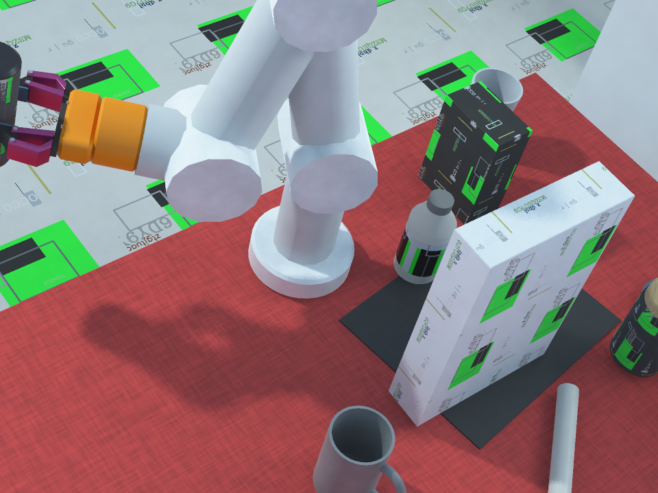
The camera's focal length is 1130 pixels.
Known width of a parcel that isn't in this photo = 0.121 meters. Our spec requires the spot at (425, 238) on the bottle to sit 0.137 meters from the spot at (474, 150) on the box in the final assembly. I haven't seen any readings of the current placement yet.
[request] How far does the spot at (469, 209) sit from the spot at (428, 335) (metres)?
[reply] 0.32 meters.
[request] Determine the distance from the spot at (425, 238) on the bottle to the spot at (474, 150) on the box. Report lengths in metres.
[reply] 0.145 meters.
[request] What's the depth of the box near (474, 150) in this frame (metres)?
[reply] 1.392 meters.
